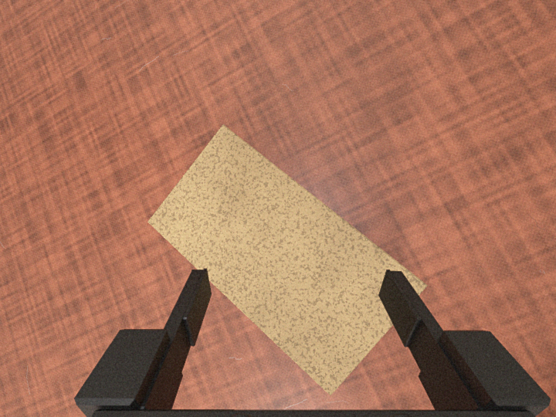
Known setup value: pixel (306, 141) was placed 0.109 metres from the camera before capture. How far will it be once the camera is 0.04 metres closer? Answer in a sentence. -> It works out to 0.069 metres.
